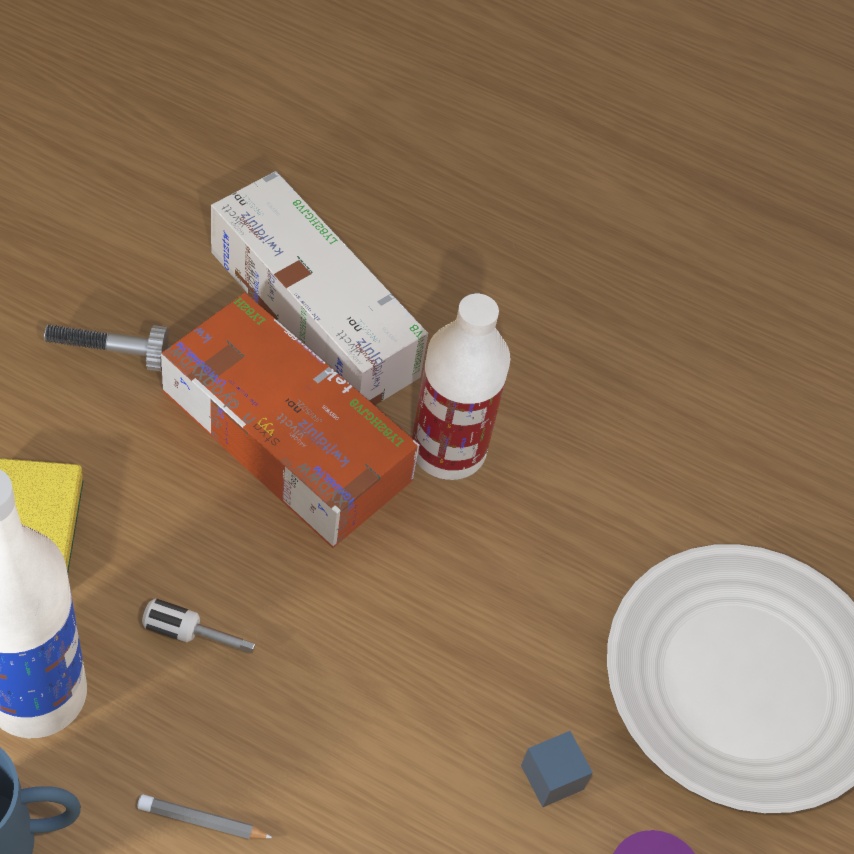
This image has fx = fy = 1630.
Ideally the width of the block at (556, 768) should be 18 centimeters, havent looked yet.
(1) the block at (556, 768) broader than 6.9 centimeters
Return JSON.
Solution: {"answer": false}
